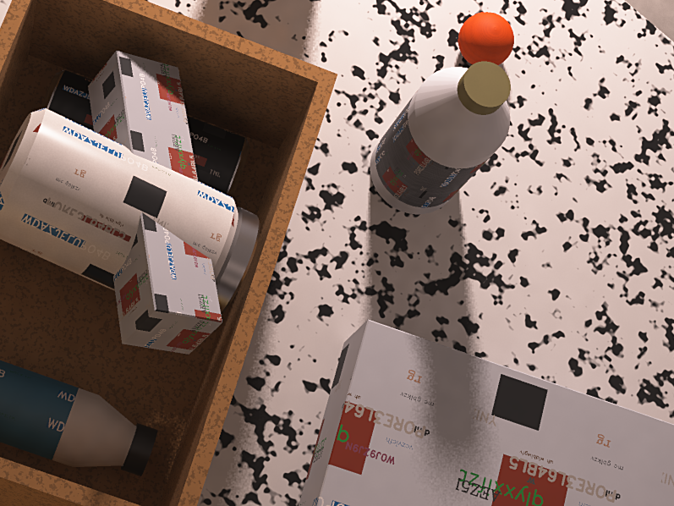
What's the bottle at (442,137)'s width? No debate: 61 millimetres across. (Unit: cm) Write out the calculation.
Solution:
True span ≈ 6.1 cm, as given
No estimate is needed, so the answer is 6.1 cm.
